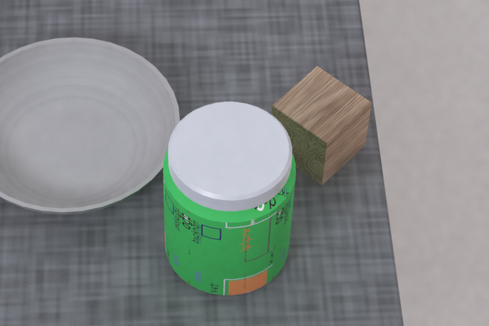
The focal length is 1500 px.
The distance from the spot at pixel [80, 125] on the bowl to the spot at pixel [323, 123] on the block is 16.9 cm.
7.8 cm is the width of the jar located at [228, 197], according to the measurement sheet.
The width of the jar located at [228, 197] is 7.8 cm.
